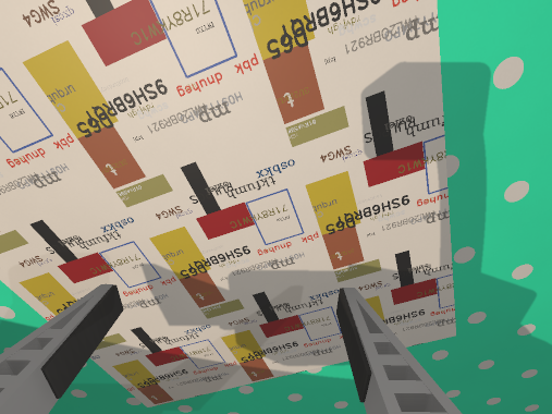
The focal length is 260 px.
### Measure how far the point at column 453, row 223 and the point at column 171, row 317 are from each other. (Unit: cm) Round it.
about 15 centimeters

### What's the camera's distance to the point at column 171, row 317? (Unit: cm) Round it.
about 14 centimeters

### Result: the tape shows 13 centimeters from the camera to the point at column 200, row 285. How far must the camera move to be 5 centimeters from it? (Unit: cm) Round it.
8 centimeters

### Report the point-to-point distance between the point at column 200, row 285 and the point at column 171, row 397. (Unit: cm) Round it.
about 11 centimeters

